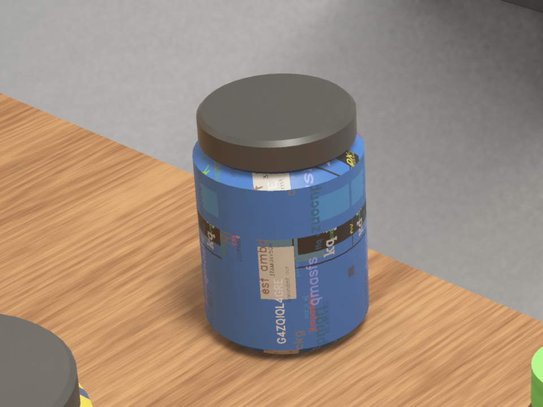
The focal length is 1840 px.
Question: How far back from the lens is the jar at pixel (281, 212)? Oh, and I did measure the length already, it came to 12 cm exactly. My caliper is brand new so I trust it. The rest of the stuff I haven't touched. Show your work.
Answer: Real span = 12.0 cm (your figure)
Opposite edges: (276, 73), (284, 353)
Apparent span = √((284 − 276)² + (353 − 73)²) = 280 px
Distance from the camera = focal length × real span ÷ apparent span = 1840 × 12.0 ÷ 280 = 78.9 cm
